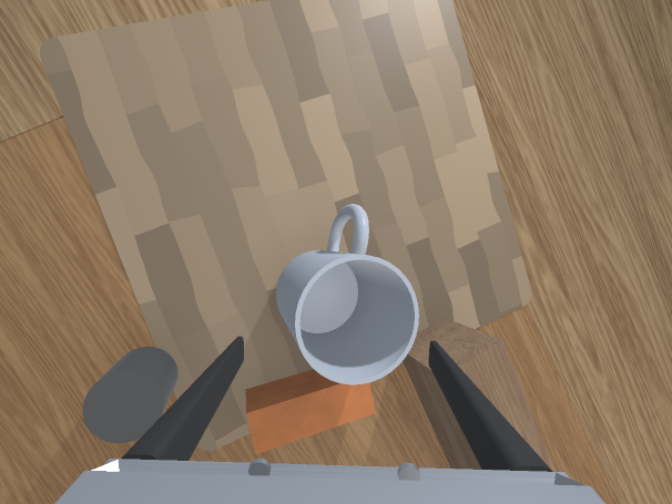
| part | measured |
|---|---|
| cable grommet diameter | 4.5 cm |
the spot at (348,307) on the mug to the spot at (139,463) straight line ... 24.7 cm
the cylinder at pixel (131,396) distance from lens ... 23.1 cm
